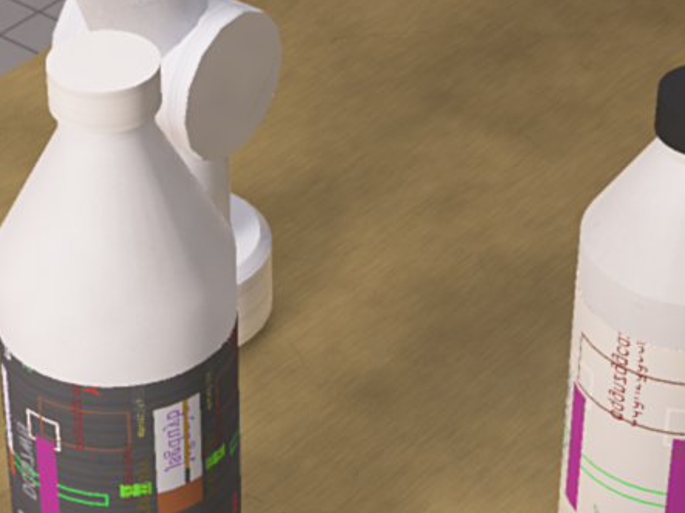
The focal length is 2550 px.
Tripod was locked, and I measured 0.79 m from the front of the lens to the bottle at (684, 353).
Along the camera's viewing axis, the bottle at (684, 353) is 0.79 m out.
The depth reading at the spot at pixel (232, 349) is 0.762 m.
